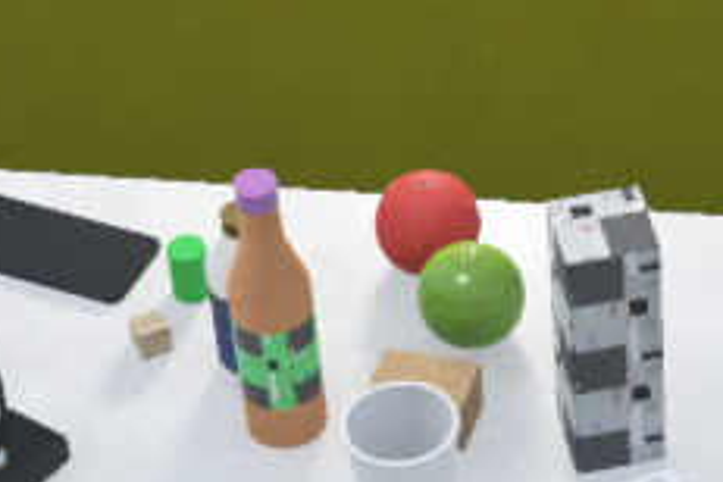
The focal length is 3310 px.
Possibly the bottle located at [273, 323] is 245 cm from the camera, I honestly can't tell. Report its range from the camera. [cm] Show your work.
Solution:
Physical size ≈ 5.7 cm
Endpoints: (230, 314), (310, 303)
Size in the image = √((310 − 230)² + (314 − 303)²) = 81 px
Depth = focal length × physical size / size in the image = 3310 × 5.7 / 81 = 232.9 cm
